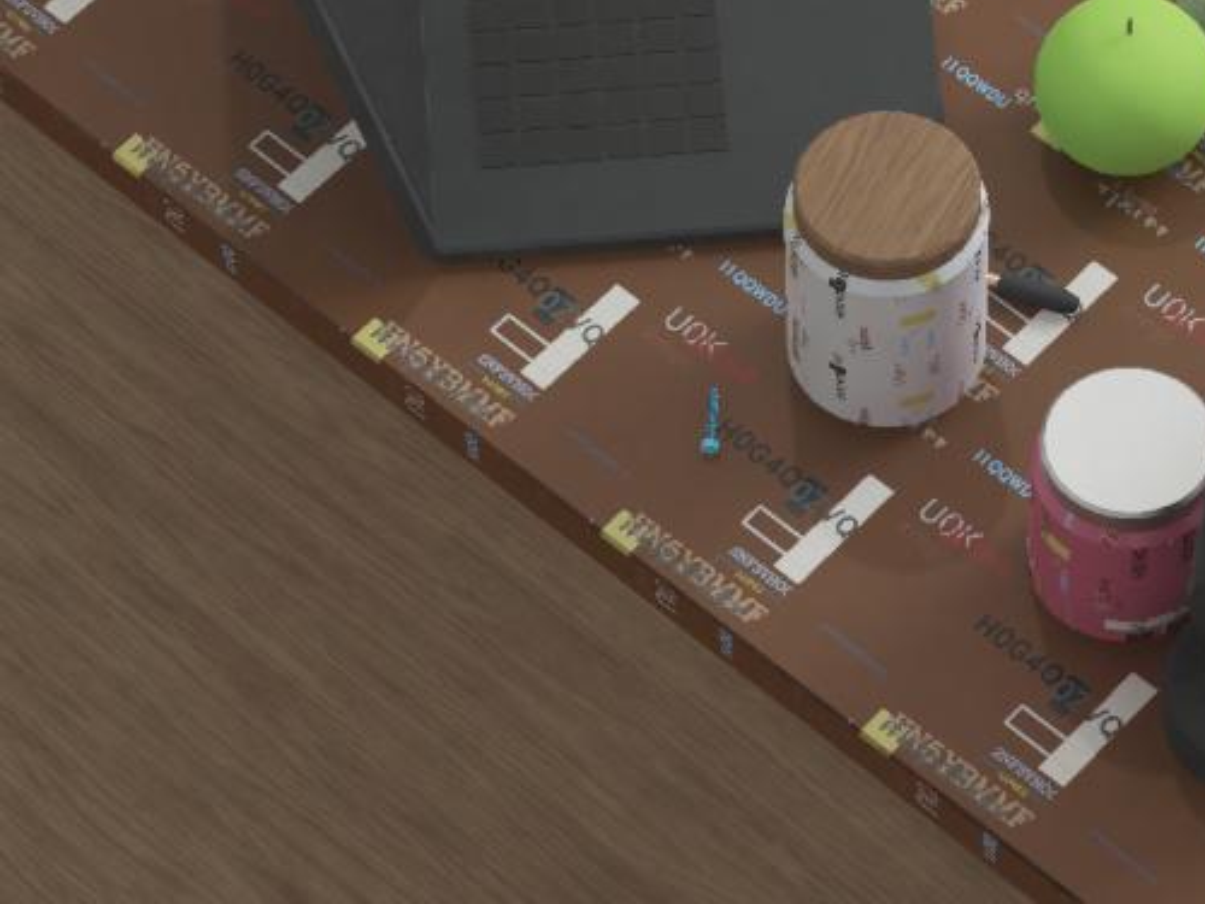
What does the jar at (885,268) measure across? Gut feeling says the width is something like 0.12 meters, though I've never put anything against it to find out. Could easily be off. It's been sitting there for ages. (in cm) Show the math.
Distance from the camera: about 265.6 cm
Opposite edges: (786, 268), (986, 268)
Apparent span = 986 - 786 = 200 px
Focal length: about 6220 px
Real span = distance from the camera * apparent span / focal length = 265.6 * 200 / 6220 = 8.5 cm
